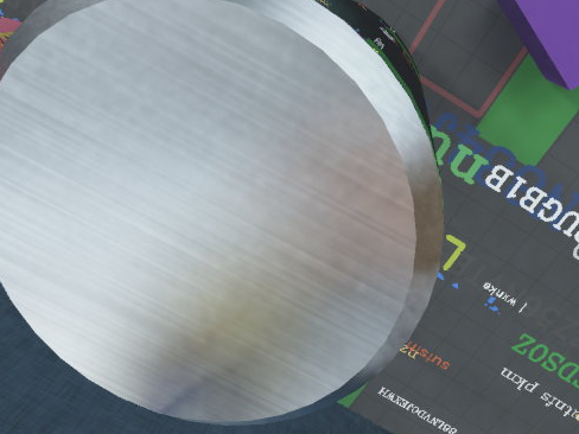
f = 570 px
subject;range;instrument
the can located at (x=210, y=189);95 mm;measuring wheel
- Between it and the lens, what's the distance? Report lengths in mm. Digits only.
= 95
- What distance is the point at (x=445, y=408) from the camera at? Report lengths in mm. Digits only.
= 249
